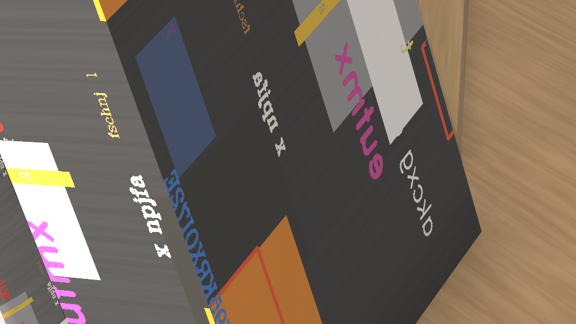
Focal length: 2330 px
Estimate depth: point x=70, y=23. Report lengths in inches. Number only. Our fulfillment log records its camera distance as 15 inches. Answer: 15
